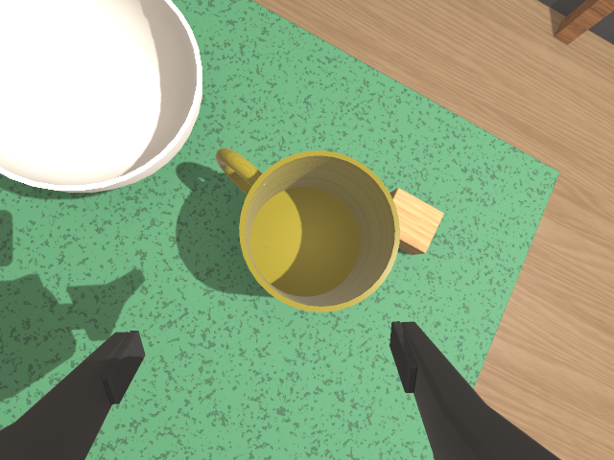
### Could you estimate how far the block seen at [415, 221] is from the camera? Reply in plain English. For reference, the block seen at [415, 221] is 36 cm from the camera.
You said it's 36 cm.

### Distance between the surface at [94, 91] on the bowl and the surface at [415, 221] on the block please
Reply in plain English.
I get 35.7 cm.

